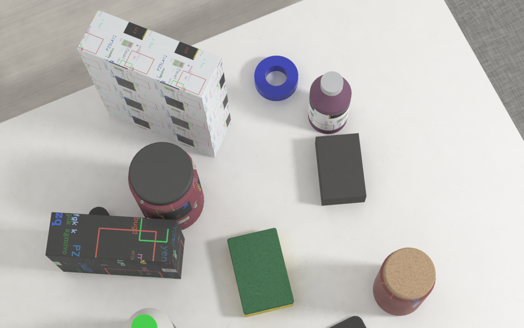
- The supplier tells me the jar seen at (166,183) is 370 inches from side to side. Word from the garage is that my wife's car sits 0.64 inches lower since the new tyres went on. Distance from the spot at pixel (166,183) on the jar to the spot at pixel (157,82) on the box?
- I get 5.1 inches.
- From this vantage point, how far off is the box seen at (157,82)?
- Close to 44.1 inches.
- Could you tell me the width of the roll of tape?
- My estimate is 2.5 inches.
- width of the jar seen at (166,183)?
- About 3.4 inches, going by the photo. Is 370 inches a typo?
